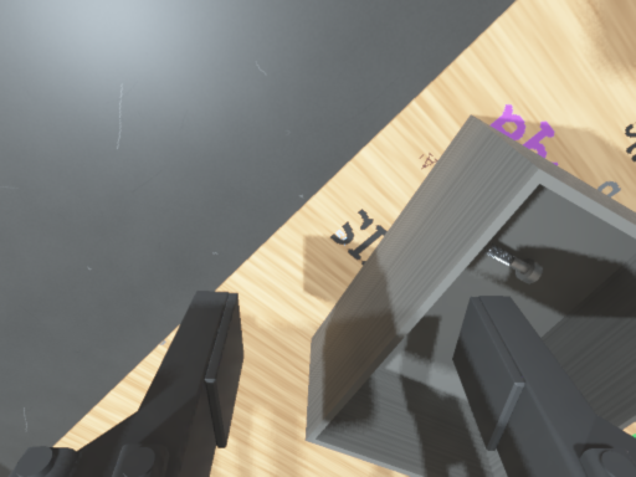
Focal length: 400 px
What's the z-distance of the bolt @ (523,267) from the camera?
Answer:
12.9 cm
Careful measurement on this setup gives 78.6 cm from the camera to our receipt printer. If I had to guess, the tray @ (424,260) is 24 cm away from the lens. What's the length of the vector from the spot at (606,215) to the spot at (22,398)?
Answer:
23.5 cm
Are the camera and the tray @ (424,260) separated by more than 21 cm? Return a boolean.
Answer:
False
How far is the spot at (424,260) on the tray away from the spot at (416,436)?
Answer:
7.7 cm
